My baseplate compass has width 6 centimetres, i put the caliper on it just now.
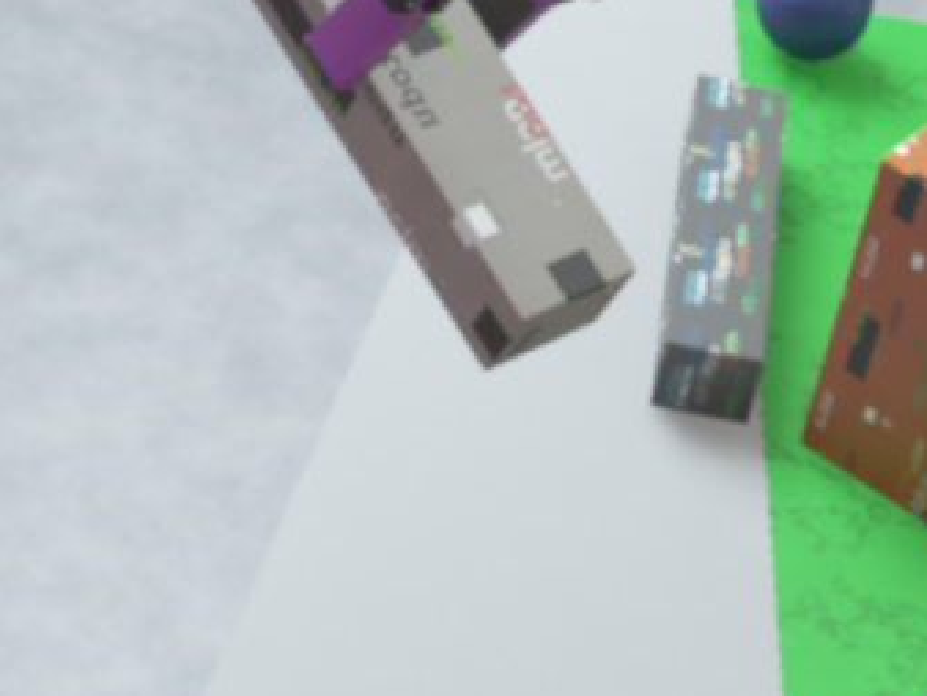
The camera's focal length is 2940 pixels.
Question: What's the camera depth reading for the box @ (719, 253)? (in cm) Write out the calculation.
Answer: Real size ≈ 4.4 cm
Endpoints: (670, 242), (770, 255)
Size in pixels = √((770 - 670)² + (255 - 242)²) = 101 px
Depth = focal length × real size / size in pixels = 2940 × 4.4 / 101 = 128.1 cm
